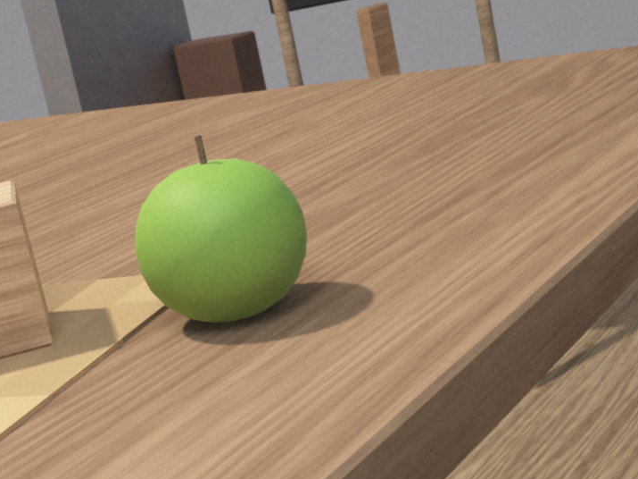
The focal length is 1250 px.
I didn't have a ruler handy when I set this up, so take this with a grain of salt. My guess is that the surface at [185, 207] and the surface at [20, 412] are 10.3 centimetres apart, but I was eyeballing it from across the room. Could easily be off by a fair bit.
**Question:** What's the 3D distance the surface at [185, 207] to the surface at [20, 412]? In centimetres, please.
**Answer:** 8.6

